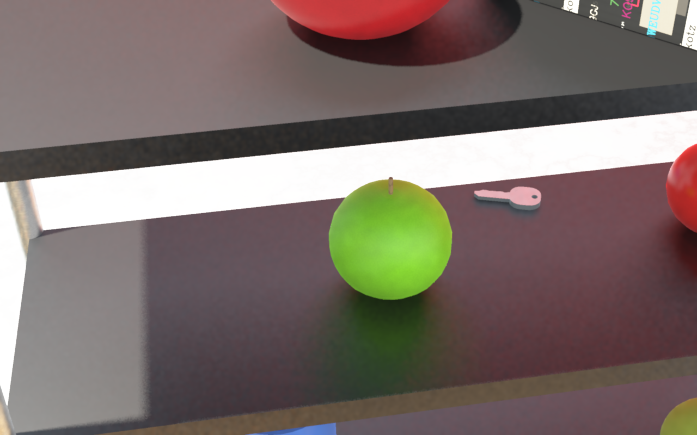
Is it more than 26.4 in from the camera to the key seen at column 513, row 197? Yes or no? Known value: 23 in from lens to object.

No

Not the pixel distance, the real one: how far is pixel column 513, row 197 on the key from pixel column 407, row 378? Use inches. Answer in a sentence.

It comes to 5.9 in.

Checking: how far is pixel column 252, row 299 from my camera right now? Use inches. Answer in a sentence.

That's 20.7 in.

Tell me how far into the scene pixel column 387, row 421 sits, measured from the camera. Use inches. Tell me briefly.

Depth: 25.8 in.

